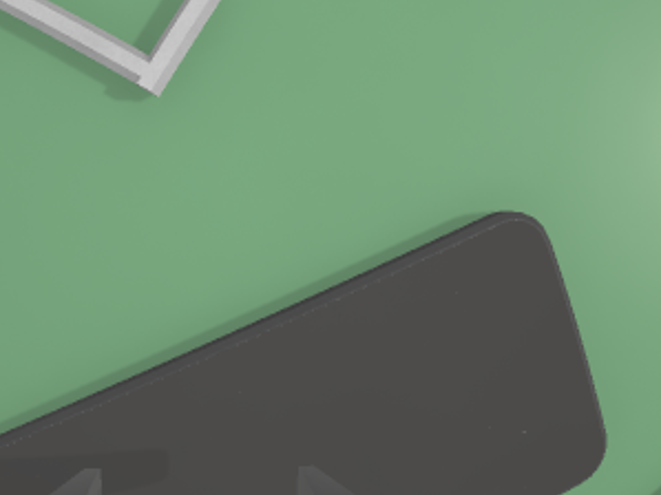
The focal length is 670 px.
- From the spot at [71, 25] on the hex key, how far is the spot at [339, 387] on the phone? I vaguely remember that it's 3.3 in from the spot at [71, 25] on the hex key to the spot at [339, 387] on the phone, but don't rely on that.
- Approx. 4.1 in.
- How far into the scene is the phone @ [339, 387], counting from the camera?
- Approx. 6 in.
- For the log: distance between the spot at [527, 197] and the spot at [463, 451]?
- Approx. 2.6 in.
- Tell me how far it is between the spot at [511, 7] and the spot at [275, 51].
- Approx. 2.4 in.
